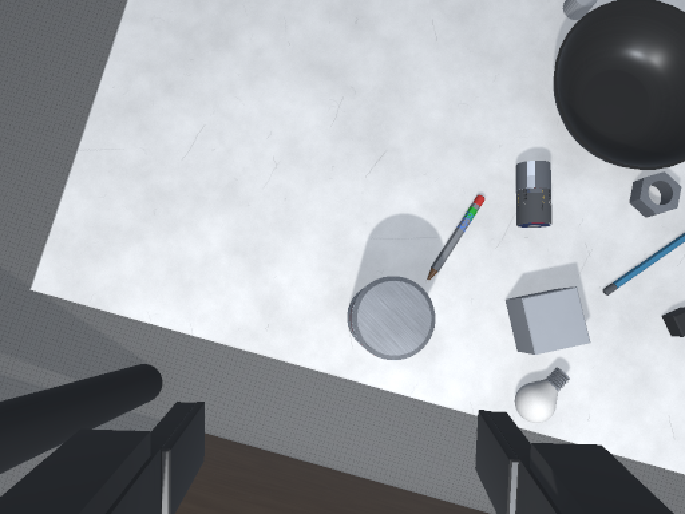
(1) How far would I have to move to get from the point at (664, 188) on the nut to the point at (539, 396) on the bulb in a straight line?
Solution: About 24.8 centimeters
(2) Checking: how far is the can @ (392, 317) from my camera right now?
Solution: About 45.4 centimeters
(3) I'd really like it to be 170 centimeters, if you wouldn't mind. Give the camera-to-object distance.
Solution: About 45.4 centimeters
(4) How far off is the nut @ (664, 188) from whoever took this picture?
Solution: About 58.5 centimeters
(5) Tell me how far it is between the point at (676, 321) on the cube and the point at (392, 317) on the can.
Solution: About 30.2 centimeters
